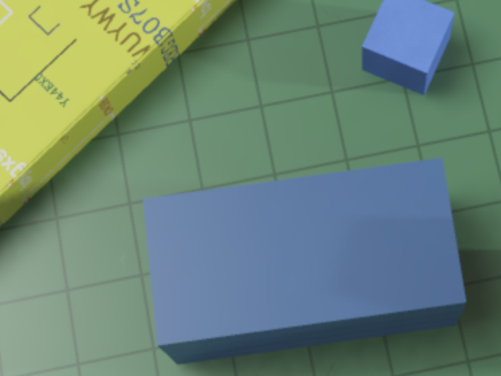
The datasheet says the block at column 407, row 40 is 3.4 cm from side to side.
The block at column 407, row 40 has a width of 3.4 cm.
